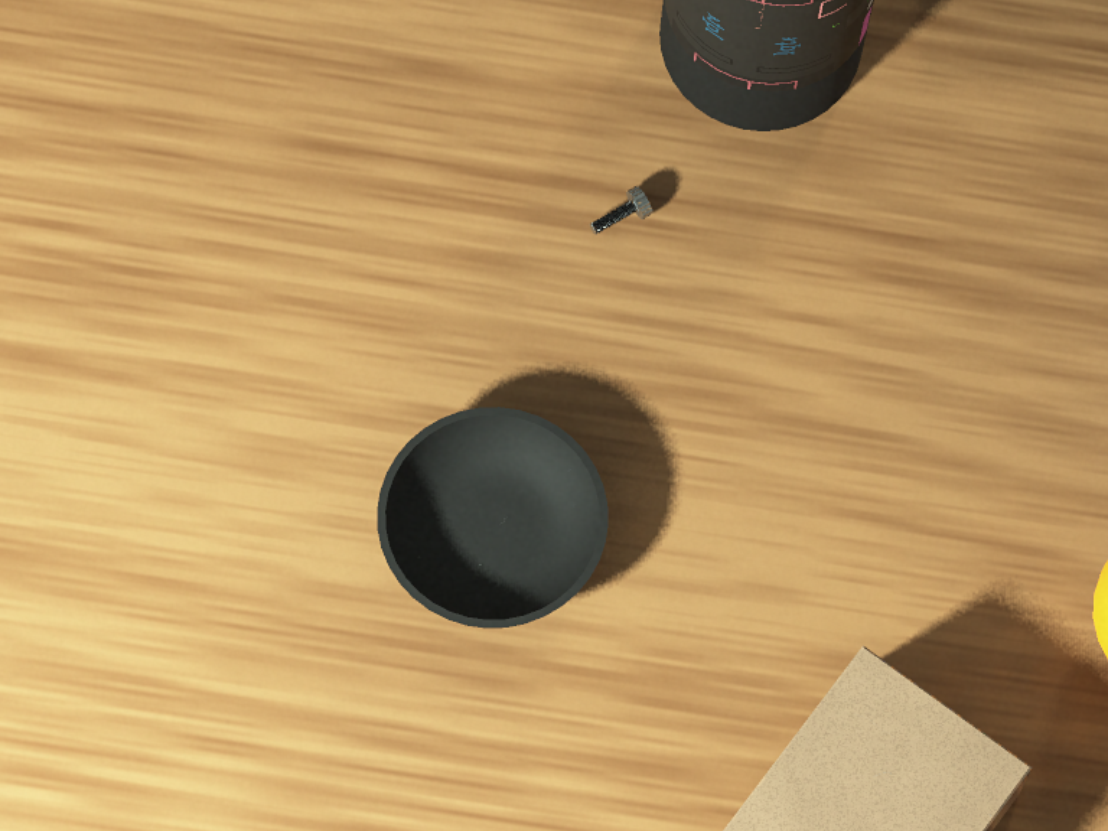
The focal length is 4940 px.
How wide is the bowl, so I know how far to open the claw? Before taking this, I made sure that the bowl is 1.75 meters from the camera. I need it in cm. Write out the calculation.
Distance = 175.0 cm (from the question)
Opposite edges: (412, 597), (572, 438)
Size in the image = √((572 − 412)² + (597 − 438)²) = 226 px
Real size = distance × size in the image ÷ focal length = 175.0 × 226 ÷ 4940 = 8.0 cm
